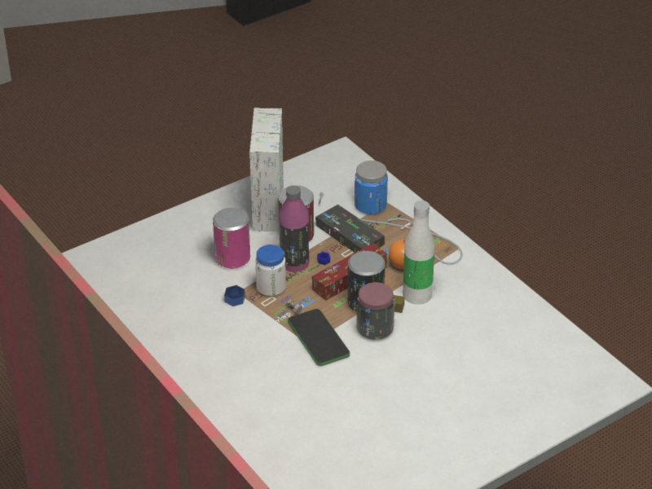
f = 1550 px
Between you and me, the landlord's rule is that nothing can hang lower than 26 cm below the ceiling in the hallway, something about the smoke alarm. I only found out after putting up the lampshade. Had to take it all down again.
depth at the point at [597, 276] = 455 cm
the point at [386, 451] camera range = 282 cm
